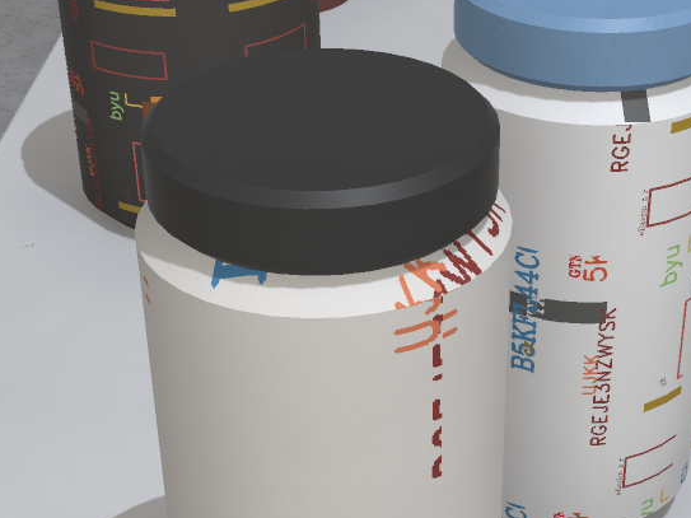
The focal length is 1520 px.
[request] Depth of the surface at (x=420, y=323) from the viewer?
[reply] Approx. 9.6 inches
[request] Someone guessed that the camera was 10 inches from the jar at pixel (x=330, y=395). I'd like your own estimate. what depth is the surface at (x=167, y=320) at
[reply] Approx. 10.1 inches
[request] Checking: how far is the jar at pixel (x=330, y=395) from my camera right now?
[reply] Approx. 9.7 inches
